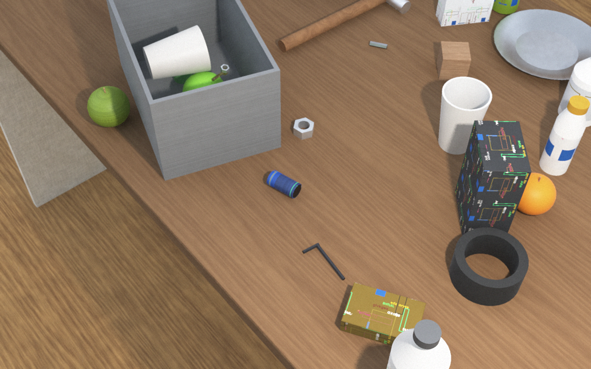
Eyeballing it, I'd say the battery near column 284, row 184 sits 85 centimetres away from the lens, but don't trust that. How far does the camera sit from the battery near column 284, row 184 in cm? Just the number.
115
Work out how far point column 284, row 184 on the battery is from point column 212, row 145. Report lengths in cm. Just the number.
13
